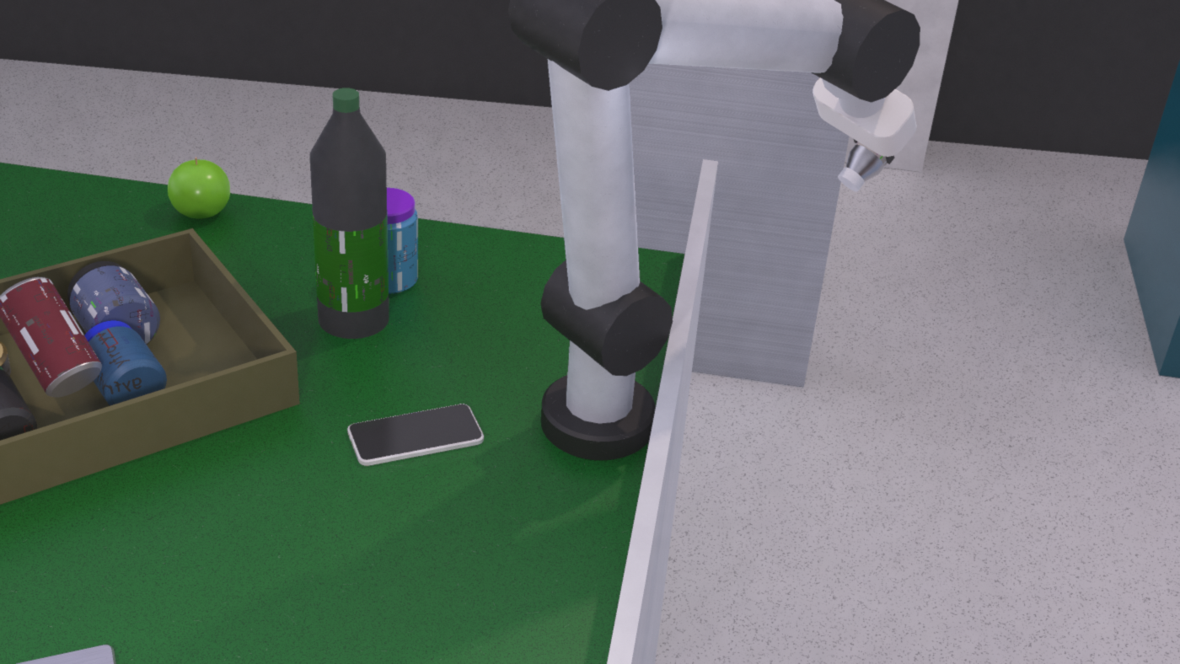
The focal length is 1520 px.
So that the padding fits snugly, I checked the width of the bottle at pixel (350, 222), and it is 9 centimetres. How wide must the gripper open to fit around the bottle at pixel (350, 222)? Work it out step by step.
Physical size = 9.0 cm (as stated)
No estimate is needed, so the answer is 9.0 cm.
